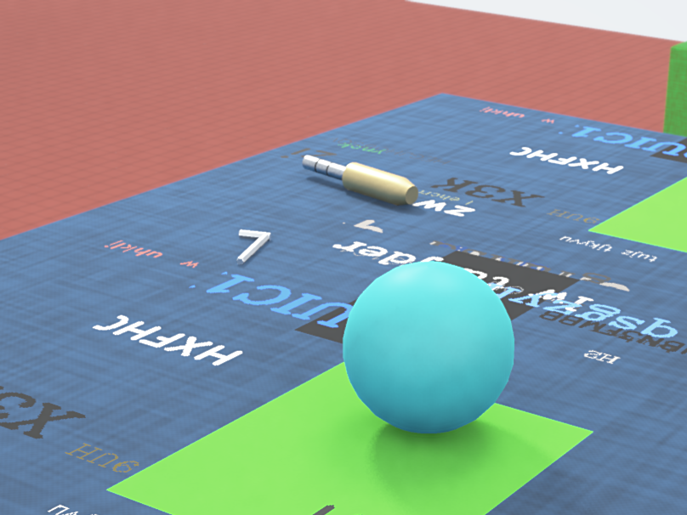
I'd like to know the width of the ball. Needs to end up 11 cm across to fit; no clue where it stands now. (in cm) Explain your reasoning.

Depth ≈ 44.2 cm
Edges: (343, 347), (513, 347)
Size in pixels = 513 - 343 = 170 px
Focal length ≈ 1560 px
Real size = depth × size in pixels / focal length = 44.2 × 170 / 1560 = 4.8 cm
